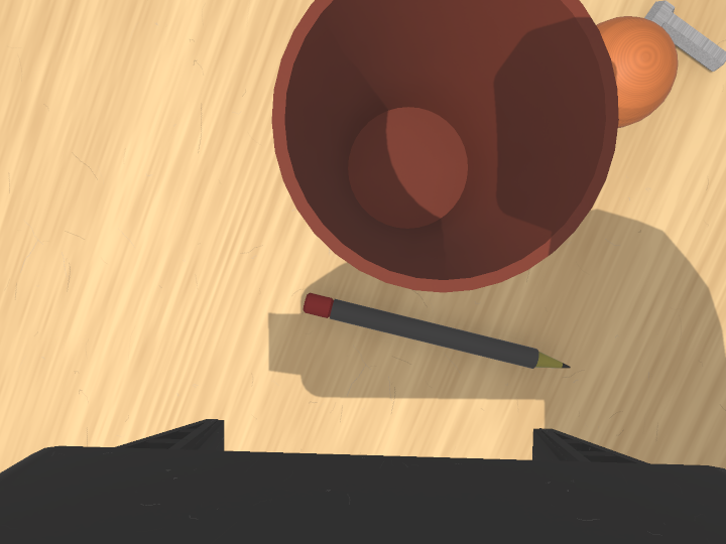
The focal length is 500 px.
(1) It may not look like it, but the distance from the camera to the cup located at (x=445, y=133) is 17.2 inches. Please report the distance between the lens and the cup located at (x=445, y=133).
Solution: 17.2 inches
